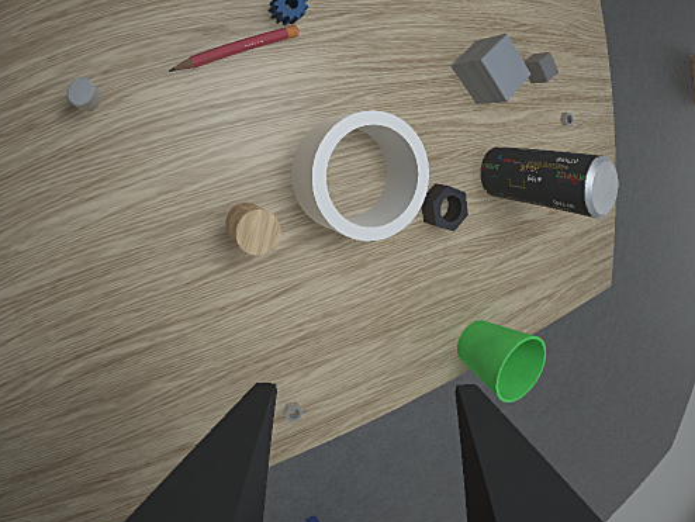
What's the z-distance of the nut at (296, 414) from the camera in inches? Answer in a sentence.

The camera is 14.5 inches from the nut at (296, 414).

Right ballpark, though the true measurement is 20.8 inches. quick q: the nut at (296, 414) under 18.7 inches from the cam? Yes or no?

No

